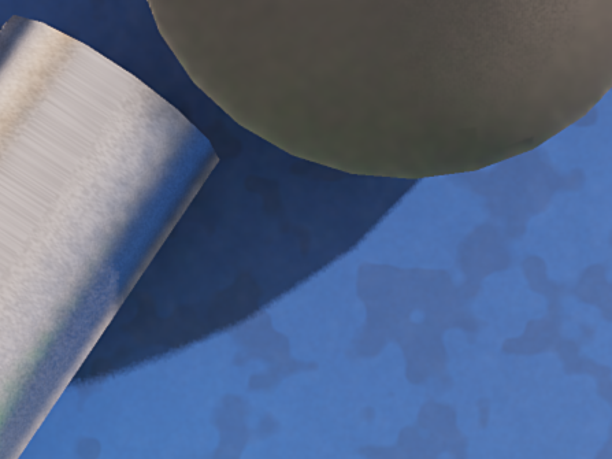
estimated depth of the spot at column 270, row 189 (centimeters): 42
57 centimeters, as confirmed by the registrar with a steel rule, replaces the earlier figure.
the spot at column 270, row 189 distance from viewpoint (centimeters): 57
